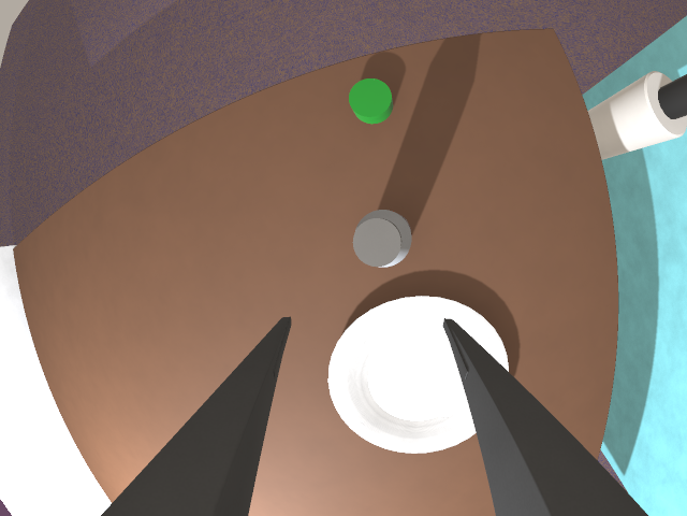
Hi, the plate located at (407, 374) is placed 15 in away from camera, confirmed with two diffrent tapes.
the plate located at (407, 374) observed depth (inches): 15
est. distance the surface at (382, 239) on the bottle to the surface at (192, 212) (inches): 13.1
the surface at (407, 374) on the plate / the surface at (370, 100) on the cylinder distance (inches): 13.4
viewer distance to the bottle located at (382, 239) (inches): 8.5
